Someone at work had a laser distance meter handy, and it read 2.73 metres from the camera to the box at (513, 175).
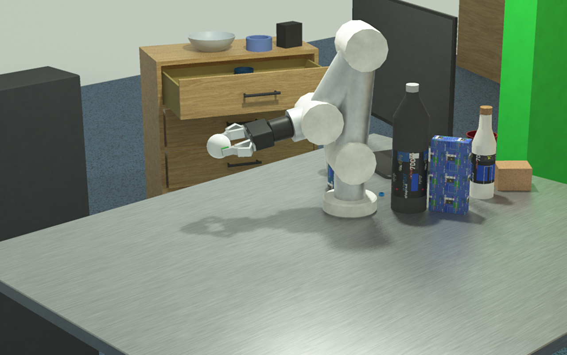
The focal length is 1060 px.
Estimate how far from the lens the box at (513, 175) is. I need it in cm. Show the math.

Distance = 273.0 cm (from the question)
Answer: 273.0 cm
